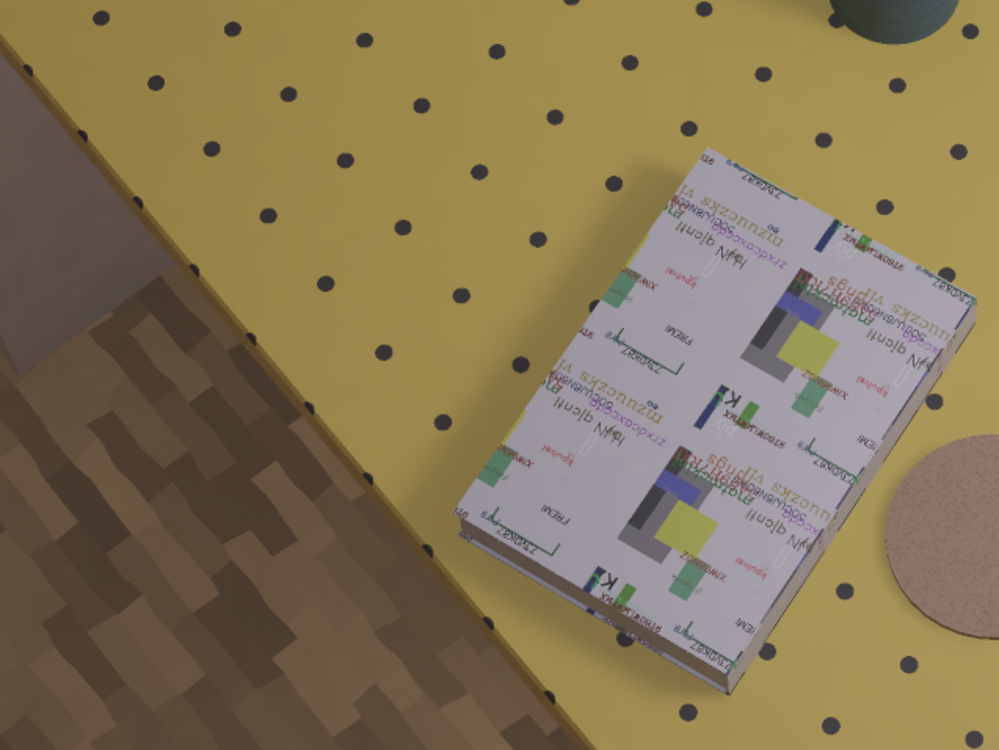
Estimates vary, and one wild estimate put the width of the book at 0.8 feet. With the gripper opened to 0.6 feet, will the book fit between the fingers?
yep
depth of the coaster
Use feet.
about 6.9 feet
